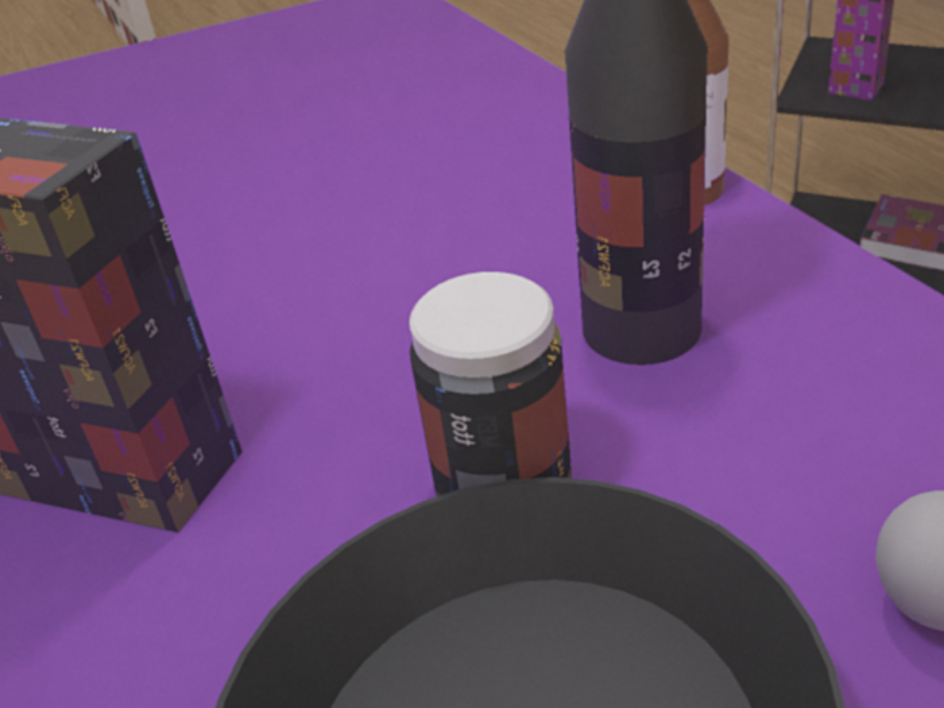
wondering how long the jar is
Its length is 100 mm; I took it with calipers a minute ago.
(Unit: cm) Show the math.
Actual span ≈ 10.0 cm (from the question)
There's nothing to calculate: the length is 10.0 cm.
